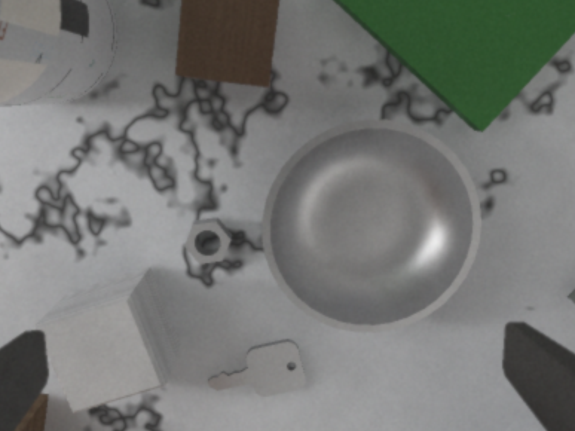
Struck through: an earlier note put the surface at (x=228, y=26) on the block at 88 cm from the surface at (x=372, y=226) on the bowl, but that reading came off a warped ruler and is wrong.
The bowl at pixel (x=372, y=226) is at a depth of 22.2 cm.
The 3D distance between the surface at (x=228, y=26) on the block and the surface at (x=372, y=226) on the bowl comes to 9.5 cm.
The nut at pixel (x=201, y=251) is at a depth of 22 cm.
